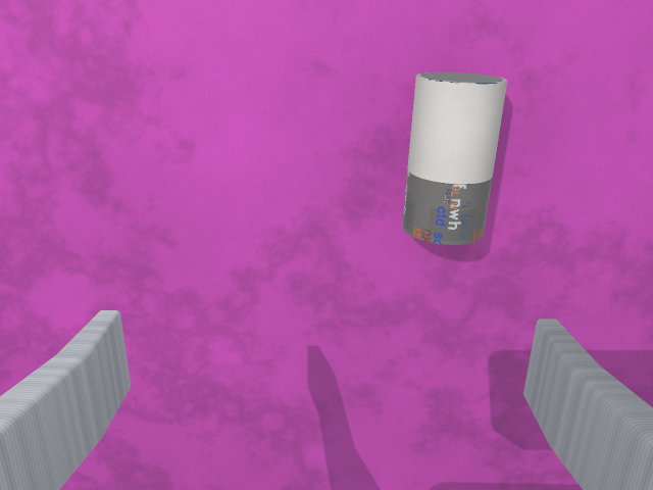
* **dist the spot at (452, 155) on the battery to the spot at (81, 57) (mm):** 149
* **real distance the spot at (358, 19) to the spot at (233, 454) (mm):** 227
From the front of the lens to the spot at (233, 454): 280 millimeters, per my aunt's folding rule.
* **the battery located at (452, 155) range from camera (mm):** 187
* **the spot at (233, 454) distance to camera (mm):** 280
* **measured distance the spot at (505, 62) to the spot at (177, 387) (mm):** 201
